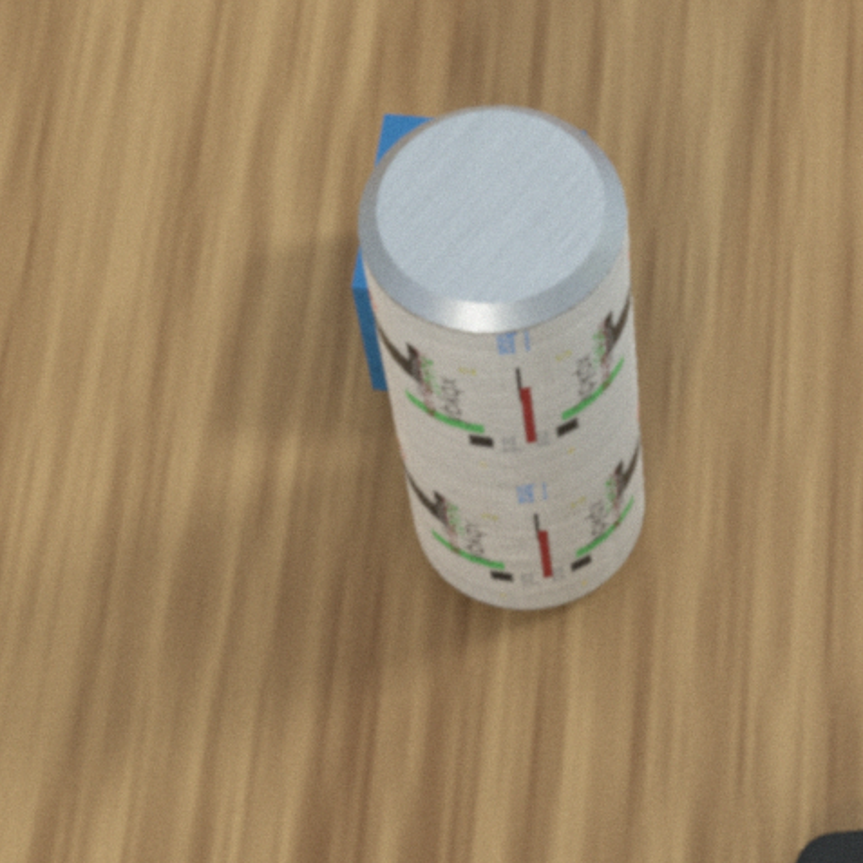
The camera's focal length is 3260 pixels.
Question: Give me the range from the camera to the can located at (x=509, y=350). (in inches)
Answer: 25.1 in.

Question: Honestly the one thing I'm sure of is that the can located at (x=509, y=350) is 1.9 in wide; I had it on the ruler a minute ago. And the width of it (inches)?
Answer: 1.9 in.

